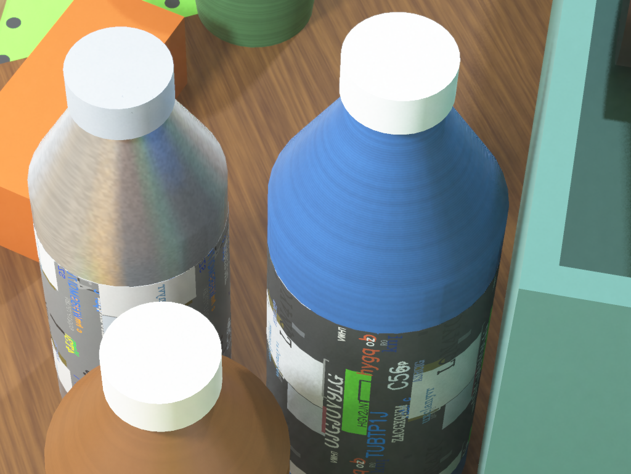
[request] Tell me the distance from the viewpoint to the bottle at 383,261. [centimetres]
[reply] around 50.4 centimetres
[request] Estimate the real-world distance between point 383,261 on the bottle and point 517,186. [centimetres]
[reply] around 20.3 centimetres
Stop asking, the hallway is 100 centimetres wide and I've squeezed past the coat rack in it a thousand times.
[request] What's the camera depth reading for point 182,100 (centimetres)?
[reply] around 71.9 centimetres
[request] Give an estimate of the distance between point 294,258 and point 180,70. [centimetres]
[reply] around 21.2 centimetres
